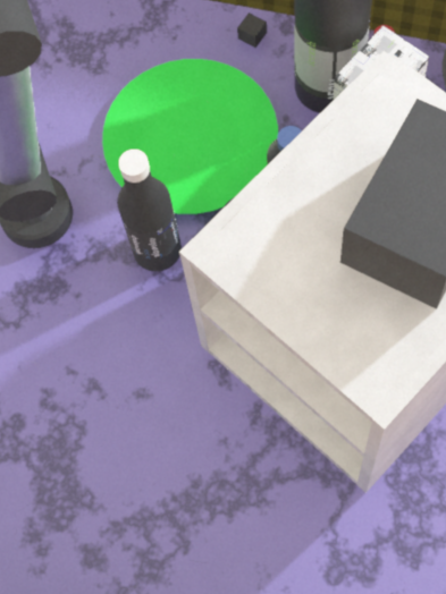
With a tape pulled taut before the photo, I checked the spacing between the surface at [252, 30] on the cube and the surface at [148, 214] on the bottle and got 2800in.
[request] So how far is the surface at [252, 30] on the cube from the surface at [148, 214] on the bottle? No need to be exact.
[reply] That 2800in doesn't fit this picture. I'd estimate 14in.
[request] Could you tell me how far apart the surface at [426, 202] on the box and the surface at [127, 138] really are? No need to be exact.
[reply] about 22in
